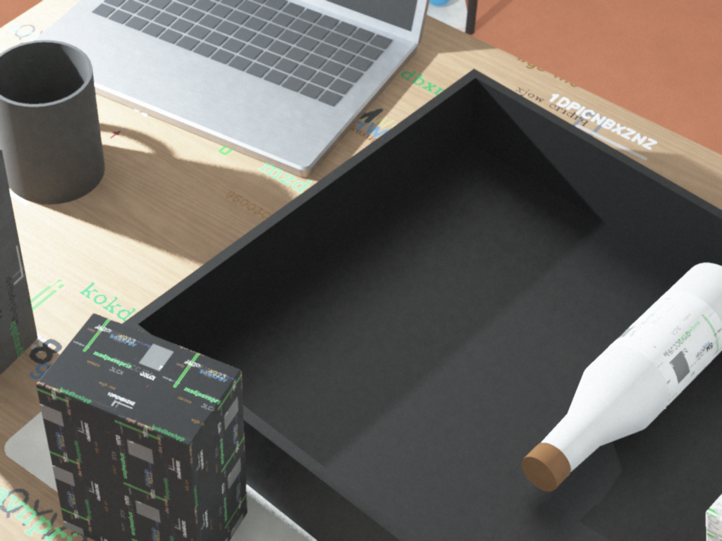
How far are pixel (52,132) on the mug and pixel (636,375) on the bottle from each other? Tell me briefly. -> Going straight from pixel (52,132) on the mug to pixel (636,375) on the bottle covers 49.8 cm.
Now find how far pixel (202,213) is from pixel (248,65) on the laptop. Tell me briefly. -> Measured point to point, pixel (248,65) on the laptop and pixel (202,213) are 18.3 cm apart.
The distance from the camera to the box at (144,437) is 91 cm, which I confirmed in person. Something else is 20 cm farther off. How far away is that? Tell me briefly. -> Going by the figure you gave, it's 111 cm.
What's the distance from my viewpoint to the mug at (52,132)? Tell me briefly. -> The mug at (52,132) has a depth from the camera of 120.1 cm.
